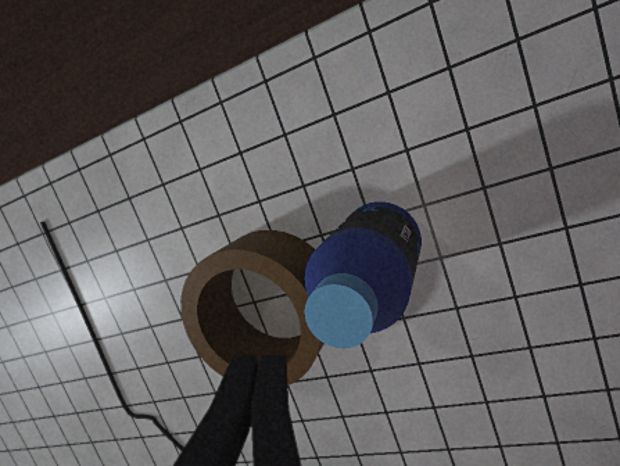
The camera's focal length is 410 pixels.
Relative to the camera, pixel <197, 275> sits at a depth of 273 millimeters.
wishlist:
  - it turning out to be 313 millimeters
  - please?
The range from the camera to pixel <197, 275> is 273 millimeters.
